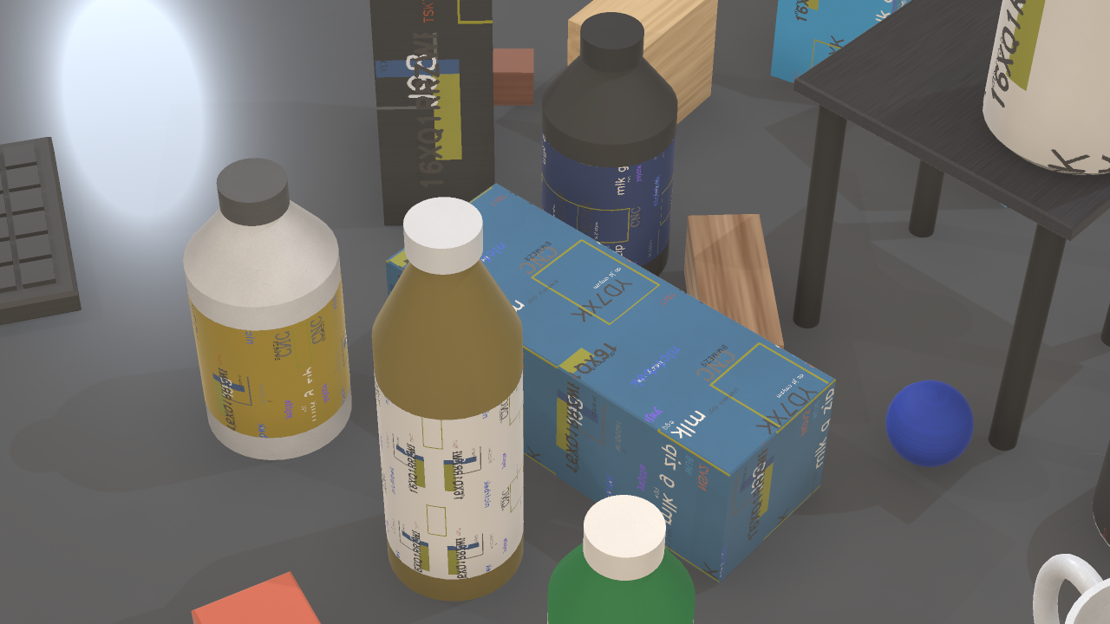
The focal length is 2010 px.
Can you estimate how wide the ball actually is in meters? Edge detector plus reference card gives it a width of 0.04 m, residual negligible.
0.04 m
